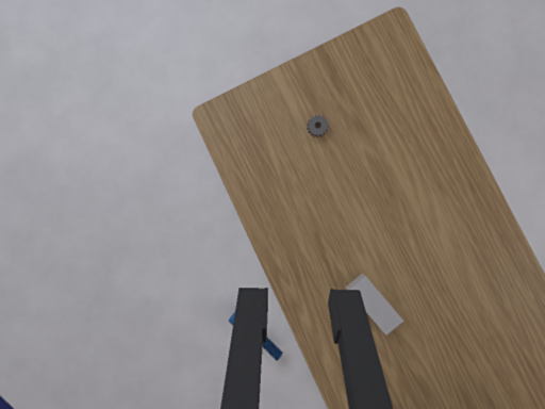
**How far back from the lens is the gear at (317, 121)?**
31.3cm from the camera.

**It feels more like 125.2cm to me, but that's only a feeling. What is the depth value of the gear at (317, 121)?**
I'd say 31.3cm.

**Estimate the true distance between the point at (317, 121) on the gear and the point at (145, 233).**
It comes to 23.7cm.

